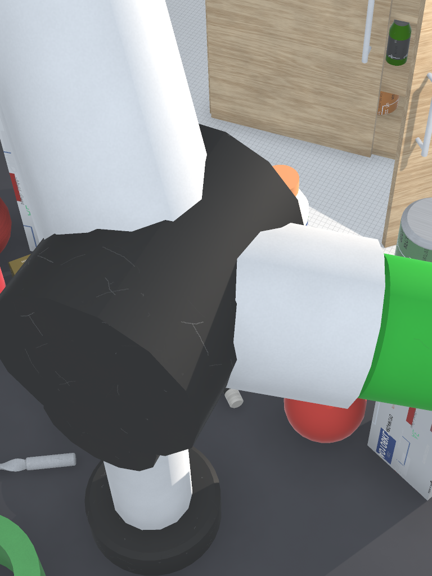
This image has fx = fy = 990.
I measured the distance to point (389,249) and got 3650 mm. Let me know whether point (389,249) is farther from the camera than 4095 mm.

No

